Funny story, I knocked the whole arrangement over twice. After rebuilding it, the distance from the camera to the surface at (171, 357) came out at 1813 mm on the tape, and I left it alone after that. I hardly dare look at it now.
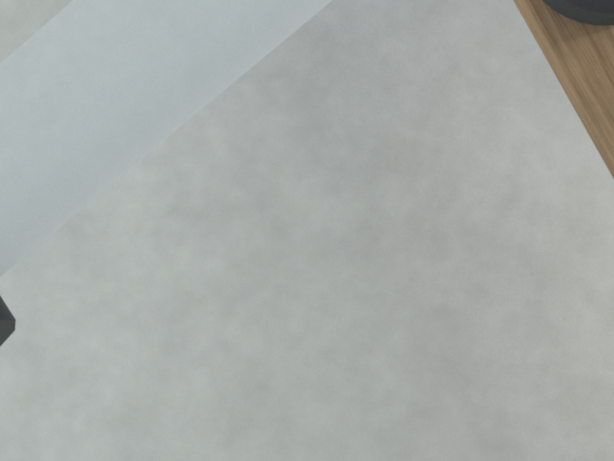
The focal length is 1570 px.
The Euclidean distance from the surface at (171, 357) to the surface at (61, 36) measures 1218 mm.
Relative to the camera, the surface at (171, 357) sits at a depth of 1813 mm.
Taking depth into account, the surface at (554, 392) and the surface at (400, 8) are 489 mm apart.
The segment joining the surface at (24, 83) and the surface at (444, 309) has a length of 1243 mm.
